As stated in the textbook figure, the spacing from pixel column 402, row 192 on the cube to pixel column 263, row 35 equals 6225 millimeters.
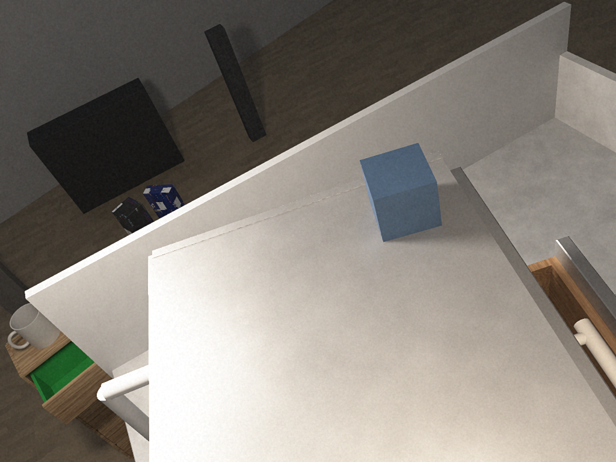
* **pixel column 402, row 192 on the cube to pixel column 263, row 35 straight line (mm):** 6225
